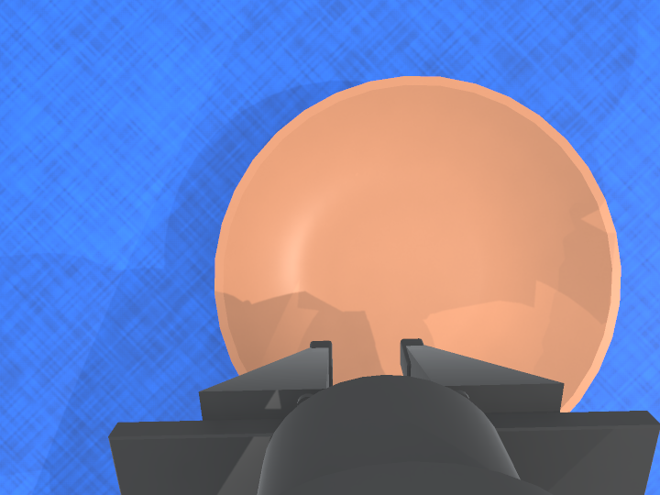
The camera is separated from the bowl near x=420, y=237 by 18 cm.
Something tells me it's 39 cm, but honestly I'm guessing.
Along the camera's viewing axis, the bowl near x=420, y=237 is 18 cm out.
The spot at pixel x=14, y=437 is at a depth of 18 cm.
